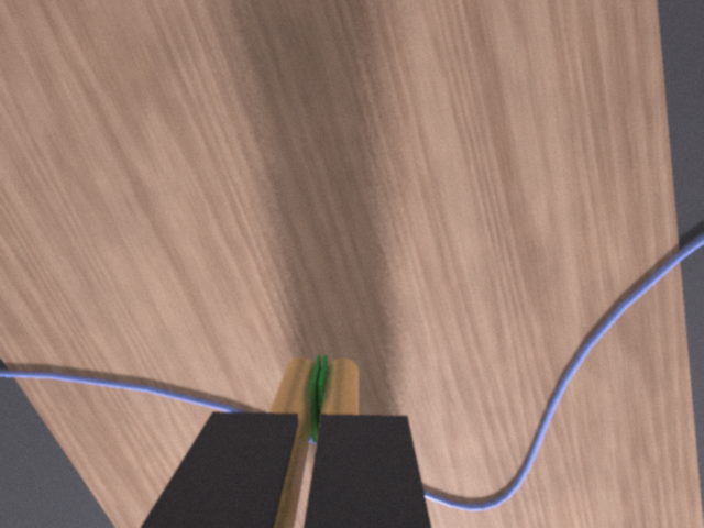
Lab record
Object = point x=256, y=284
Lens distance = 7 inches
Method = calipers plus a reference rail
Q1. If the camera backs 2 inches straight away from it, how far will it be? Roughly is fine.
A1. 9 inches

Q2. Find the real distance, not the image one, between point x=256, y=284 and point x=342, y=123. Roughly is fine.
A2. 4 inches

